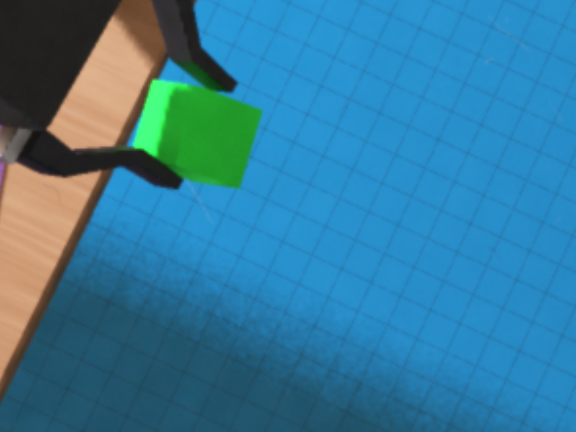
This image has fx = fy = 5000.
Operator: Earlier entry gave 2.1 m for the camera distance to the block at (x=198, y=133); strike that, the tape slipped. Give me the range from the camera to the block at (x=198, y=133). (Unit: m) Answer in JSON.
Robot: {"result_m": 1.7}
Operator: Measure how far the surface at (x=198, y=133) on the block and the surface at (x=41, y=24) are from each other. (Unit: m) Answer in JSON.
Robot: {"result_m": 0.08}
